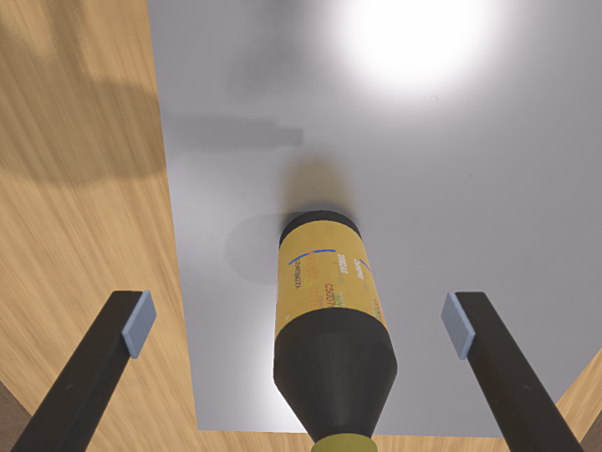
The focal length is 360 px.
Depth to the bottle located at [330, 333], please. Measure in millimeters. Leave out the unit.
177
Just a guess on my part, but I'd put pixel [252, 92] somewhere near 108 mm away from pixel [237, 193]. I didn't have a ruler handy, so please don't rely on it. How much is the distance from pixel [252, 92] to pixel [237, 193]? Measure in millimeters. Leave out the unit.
74
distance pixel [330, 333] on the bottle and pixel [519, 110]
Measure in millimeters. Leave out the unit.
193
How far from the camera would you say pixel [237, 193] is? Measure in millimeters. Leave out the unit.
268
